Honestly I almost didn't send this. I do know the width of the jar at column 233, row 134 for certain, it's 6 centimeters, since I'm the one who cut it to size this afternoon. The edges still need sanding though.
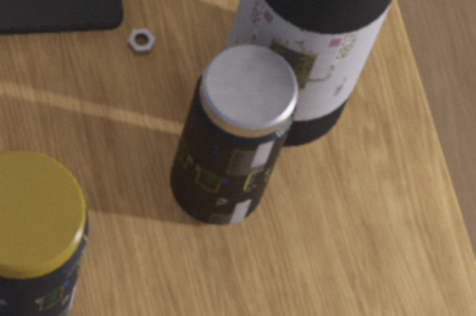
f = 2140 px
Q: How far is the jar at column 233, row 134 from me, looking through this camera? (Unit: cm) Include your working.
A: True size = 6.0 cm (from the question)
Edge pixels: (187, 116), (280, 153)
Size in pixels = sqrt((280 - 187)**2 + (153 - 116)**2) = 100 px
Distance = focal length * true size / size in pixels = 2140 * 6.0 / 100 = 128.4 cm
